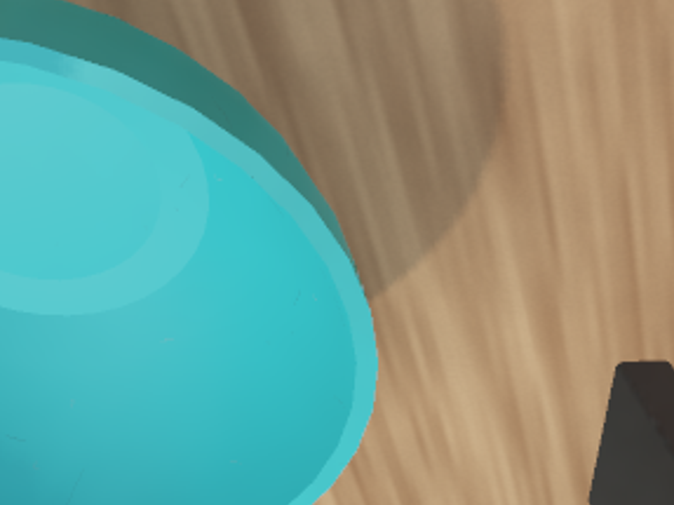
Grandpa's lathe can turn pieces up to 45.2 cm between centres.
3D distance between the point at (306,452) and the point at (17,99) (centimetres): 7.4
